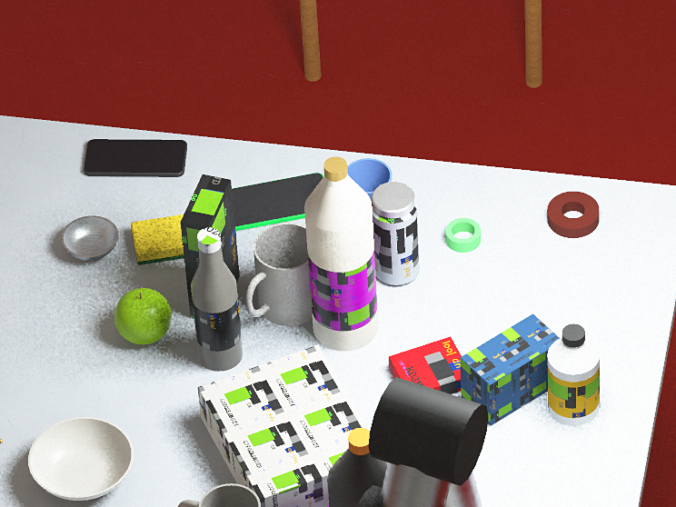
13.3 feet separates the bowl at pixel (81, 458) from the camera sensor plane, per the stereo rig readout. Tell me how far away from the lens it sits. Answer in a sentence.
The camera is separated from the bowl at pixel (81, 458) by 13.3 feet.
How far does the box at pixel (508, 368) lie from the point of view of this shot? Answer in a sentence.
The camera is separated from the box at pixel (508, 368) by 13.2 feet.
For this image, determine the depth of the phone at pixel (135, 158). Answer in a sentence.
The range from the camera to the phone at pixel (135, 158) is 14.2 feet.
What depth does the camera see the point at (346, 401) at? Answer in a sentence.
Measured from the camera, the point at (346, 401) is 13.2 feet away.
